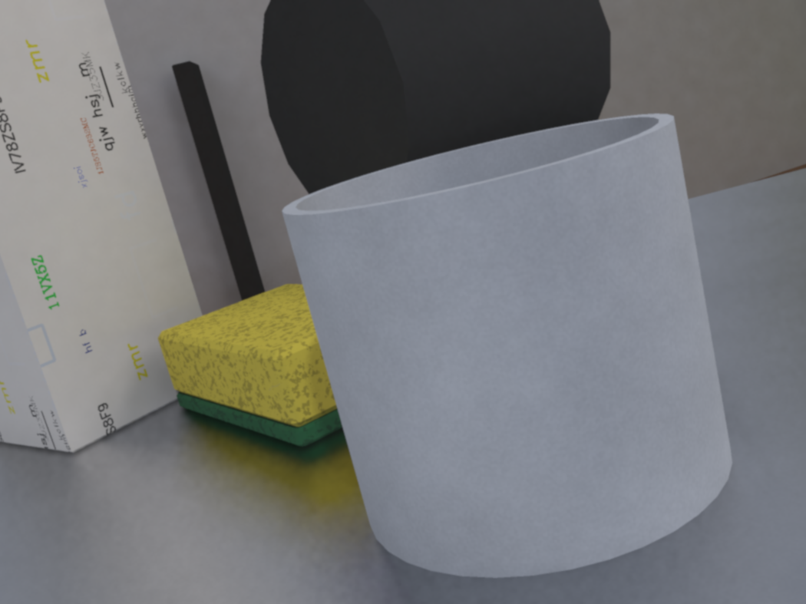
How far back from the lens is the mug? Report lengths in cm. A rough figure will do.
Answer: 16
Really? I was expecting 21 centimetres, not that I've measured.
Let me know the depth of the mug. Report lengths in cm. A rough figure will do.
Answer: 16
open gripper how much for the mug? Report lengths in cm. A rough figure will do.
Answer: 8
